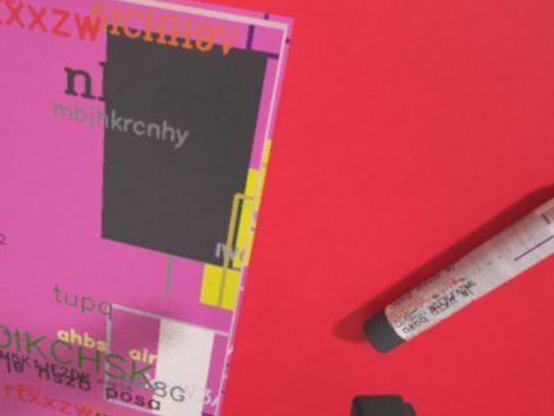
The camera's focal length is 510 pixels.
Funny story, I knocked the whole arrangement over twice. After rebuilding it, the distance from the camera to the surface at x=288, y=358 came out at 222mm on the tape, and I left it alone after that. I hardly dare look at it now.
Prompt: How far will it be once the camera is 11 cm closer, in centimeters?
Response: 11.2 cm

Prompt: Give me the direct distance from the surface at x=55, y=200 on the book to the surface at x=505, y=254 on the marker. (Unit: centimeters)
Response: 15 cm

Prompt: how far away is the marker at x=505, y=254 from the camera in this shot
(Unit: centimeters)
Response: 17.4 cm

